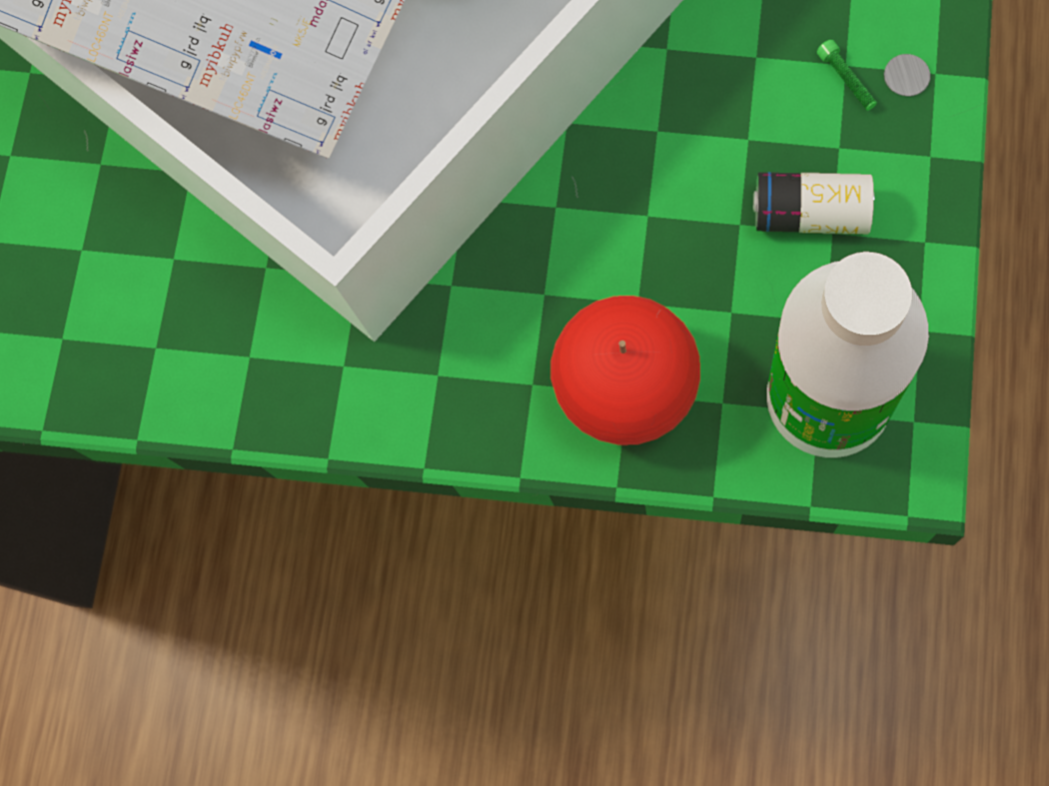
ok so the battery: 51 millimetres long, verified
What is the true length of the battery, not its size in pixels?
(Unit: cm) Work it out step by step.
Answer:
True size = 5.1 cm, as given
So the length is 5.1 cm.
